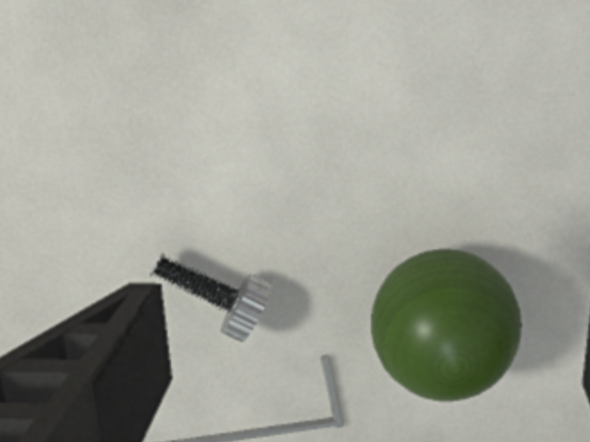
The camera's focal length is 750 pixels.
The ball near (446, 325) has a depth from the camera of 7.5 in.
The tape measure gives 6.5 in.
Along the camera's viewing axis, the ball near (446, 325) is 6.5 in out.
